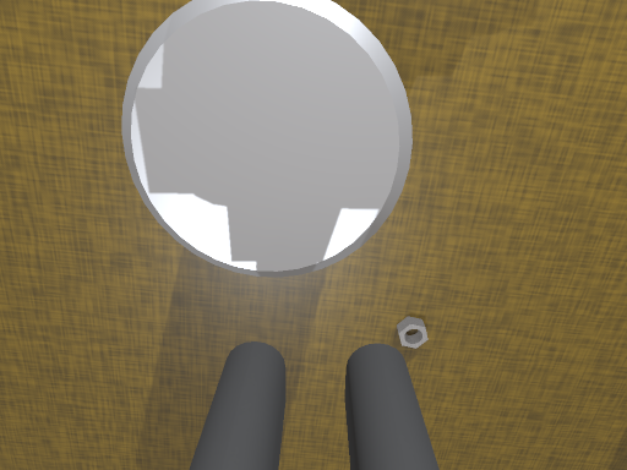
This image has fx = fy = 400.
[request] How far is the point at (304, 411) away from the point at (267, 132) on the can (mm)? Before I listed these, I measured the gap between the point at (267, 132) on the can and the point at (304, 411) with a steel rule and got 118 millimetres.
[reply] 118 millimetres
